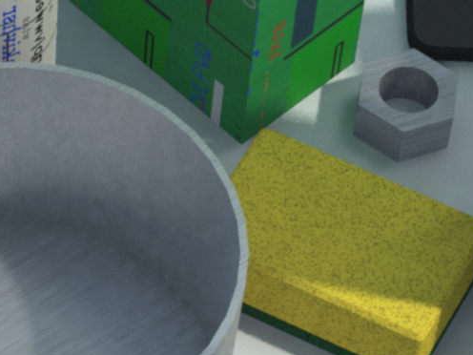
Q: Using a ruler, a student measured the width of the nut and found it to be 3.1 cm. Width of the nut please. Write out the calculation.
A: Real span = 3.1 cm (from the question)
No estimate is needed, so the answer is 3.1 cm.
